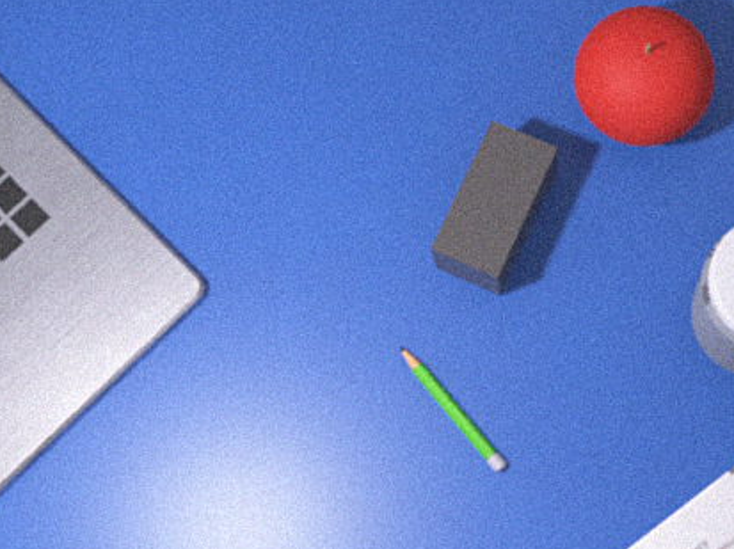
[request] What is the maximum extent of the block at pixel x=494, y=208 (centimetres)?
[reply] I'd say 8.3 cm.
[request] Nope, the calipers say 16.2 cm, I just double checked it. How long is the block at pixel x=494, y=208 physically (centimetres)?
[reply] 16.2 cm.
